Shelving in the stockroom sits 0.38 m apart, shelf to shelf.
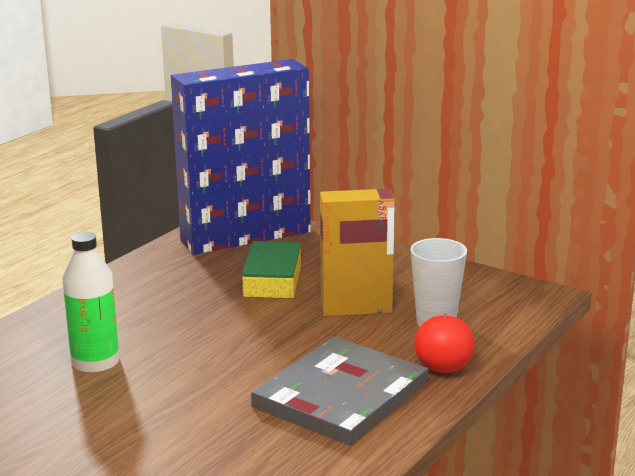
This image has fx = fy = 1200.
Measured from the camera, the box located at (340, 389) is 1.4 m away.
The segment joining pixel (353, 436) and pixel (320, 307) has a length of 0.3 m.
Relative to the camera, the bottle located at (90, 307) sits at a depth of 1.5 m.
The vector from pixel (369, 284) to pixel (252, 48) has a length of 3.6 m.
